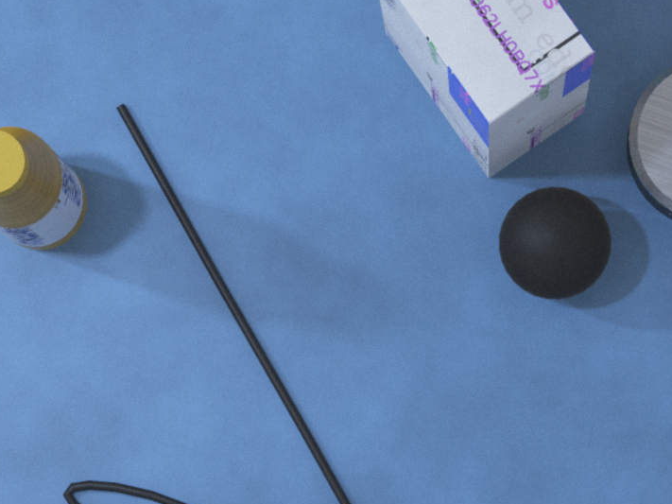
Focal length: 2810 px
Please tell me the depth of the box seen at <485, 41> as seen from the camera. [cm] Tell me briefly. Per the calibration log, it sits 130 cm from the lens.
130 cm, as you mentioned.
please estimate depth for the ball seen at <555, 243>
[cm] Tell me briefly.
Depth: 140 cm.
